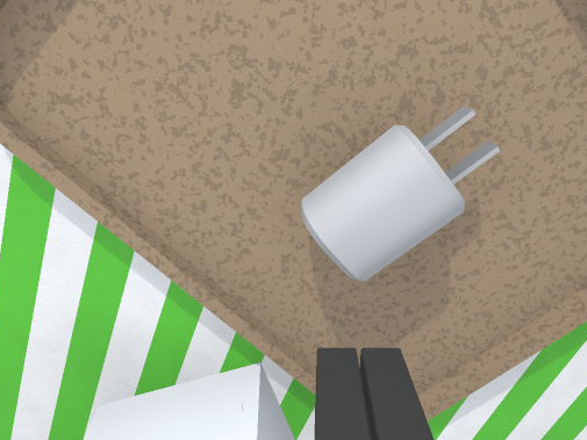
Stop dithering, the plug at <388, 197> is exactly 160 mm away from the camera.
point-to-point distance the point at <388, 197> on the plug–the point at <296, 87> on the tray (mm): 56
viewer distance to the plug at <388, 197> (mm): 160
